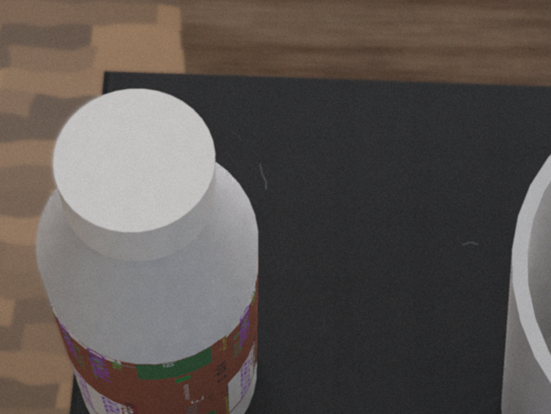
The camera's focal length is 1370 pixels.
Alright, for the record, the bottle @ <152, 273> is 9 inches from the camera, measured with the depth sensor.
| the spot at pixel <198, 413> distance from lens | 11 inches |
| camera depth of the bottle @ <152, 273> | 9 inches |
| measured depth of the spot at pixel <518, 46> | 29 inches |
